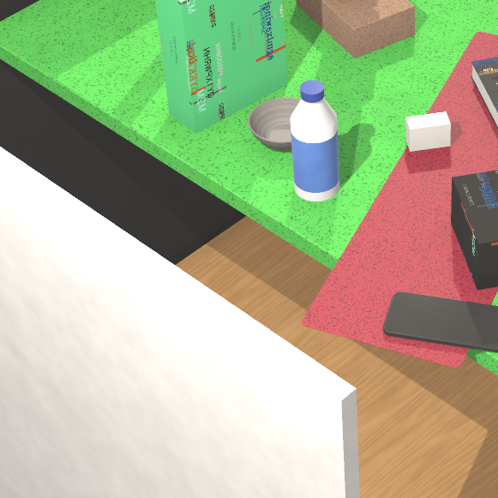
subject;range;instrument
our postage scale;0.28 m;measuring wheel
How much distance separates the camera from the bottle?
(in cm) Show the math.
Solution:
Actual span ≈ 5.8 cm
Edge pixels: (292, 141), (337, 139)
Apparent span = √((337 - 292)² + (141 - 139)²) = 45 px
Focal length ≈ 1710 px
Depth = focal length · actual span / apparent span = 1710 · 5.8 / 45 = 220.4 cm
